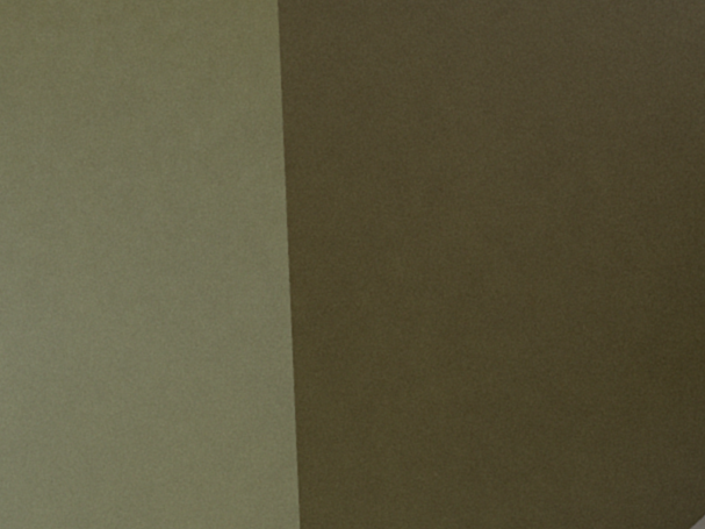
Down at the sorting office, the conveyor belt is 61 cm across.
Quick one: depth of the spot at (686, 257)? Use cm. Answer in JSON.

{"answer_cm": 32.5}

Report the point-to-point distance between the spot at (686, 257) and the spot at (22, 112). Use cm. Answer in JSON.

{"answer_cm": 17.8}

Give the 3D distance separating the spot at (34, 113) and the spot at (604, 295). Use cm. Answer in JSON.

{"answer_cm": 14}

